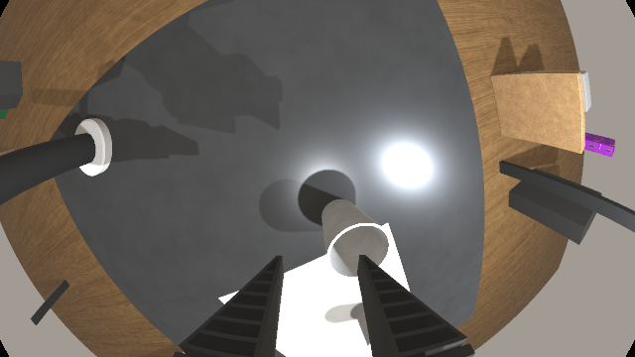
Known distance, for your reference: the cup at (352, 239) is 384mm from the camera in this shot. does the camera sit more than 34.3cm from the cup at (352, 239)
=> Yes
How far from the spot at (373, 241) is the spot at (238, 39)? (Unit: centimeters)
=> 40.2cm
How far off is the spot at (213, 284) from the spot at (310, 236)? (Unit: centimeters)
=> 24.9cm
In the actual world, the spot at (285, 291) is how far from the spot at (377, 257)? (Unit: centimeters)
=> 24.5cm
